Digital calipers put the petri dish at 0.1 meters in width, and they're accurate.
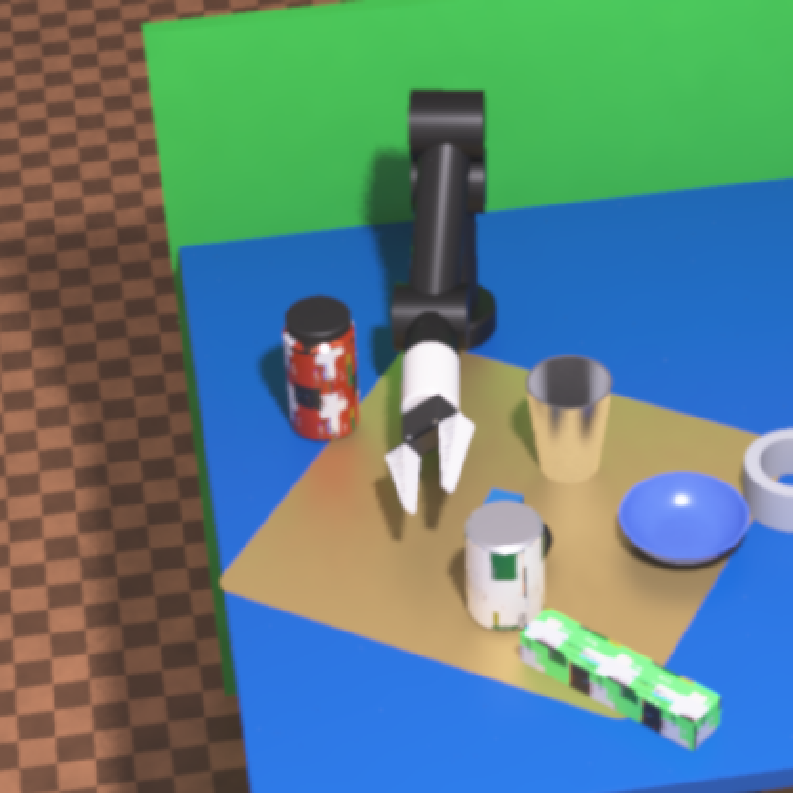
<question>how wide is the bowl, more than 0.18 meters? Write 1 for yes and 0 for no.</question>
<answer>0</answer>
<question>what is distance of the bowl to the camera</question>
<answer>About 2.72 meters.</answer>
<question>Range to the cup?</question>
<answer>That's 2.69 meters.</answer>
